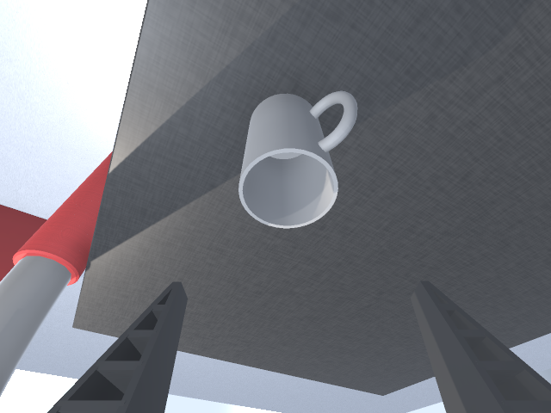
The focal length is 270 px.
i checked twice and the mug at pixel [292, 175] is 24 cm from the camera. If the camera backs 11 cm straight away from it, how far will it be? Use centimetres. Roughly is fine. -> 35 cm
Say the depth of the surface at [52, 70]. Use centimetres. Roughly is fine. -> 95 cm
